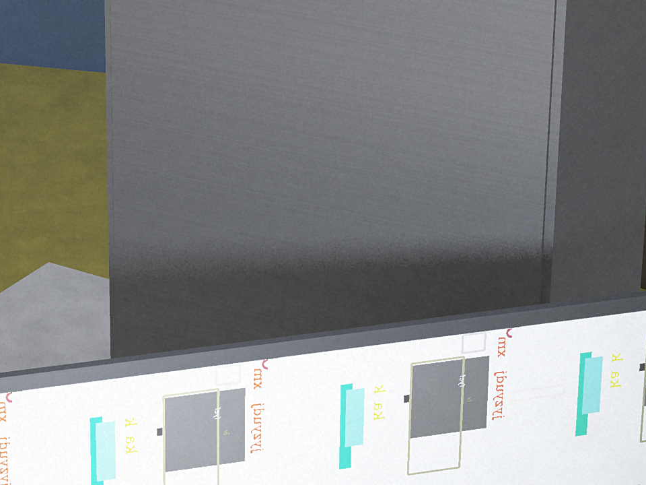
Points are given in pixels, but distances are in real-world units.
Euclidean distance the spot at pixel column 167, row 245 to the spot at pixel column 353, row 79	0.21 meters.
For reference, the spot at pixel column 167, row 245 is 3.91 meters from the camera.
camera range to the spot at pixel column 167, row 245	3.91 meters.
